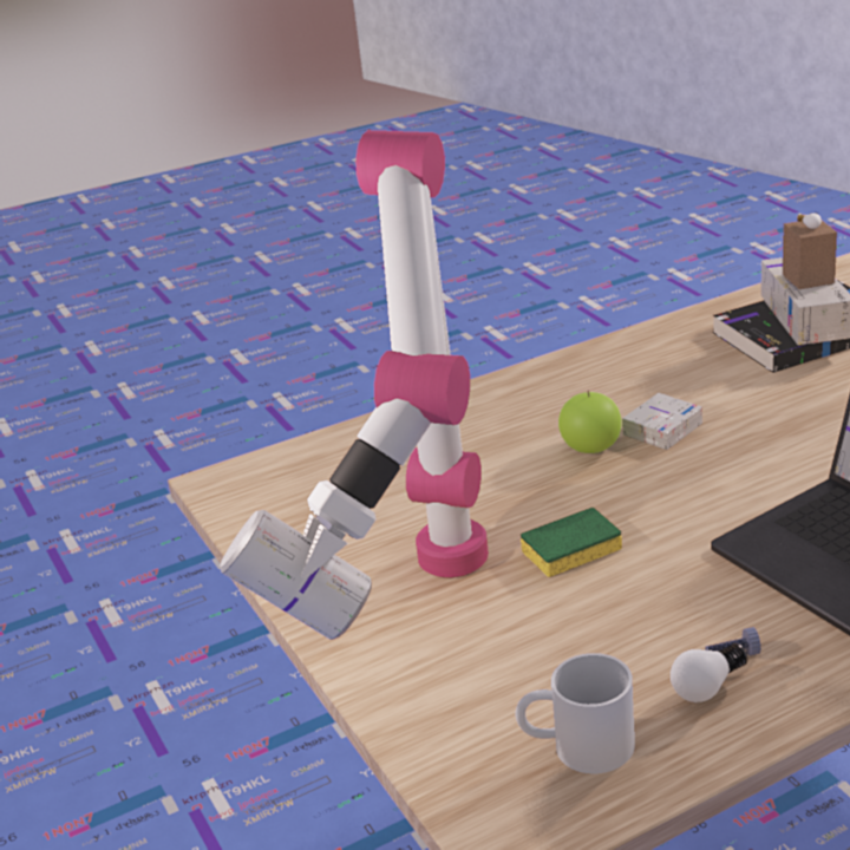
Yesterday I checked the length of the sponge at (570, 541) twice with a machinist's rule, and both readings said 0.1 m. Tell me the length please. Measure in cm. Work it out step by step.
Physical size = 10.0 cm (given)
So the length is 10.0 cm.
